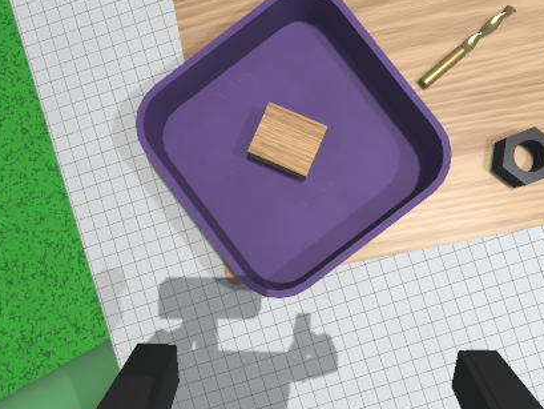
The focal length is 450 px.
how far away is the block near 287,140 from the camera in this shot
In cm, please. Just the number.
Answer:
33.6
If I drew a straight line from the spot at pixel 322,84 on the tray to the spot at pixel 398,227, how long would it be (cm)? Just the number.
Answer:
12.9
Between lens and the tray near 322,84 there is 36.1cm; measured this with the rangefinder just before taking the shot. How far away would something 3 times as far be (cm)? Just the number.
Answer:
108.3
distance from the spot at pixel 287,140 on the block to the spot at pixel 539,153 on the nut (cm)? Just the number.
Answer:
19.2
